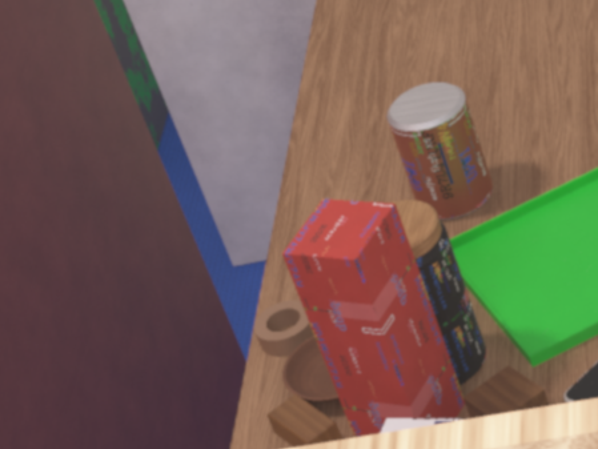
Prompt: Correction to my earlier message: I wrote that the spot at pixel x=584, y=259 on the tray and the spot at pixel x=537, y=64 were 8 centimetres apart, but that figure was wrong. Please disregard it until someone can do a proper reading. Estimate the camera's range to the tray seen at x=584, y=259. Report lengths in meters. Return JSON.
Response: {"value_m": 1.75}

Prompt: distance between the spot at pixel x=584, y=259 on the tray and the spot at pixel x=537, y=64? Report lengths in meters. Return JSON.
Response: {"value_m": 0.34}

